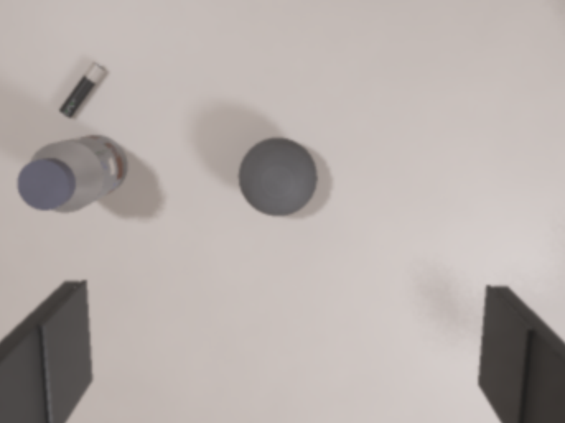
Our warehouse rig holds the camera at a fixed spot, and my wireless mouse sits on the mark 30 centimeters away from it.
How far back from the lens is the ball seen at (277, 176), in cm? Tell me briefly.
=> Estimated at 42.4 centimeters.
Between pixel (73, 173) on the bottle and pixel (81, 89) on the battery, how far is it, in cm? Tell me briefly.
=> Close to 10.4 centimeters.
